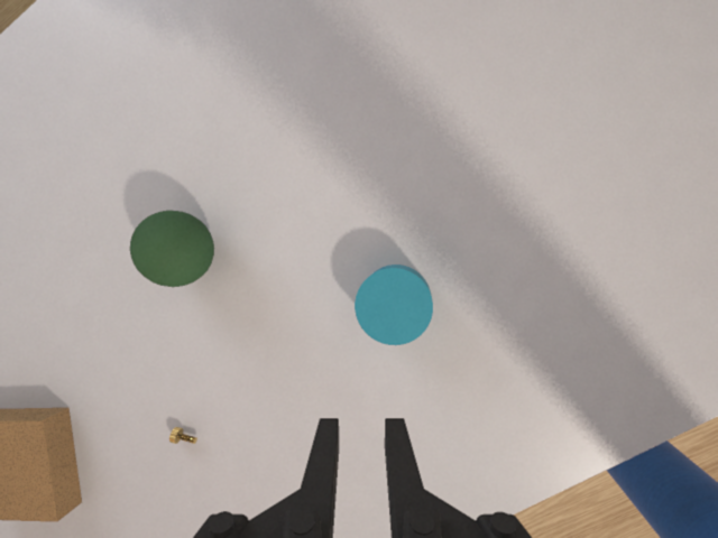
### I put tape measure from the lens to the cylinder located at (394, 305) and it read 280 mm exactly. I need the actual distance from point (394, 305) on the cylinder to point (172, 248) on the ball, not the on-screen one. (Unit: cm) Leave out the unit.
16

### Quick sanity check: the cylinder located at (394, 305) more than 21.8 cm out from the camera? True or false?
True.

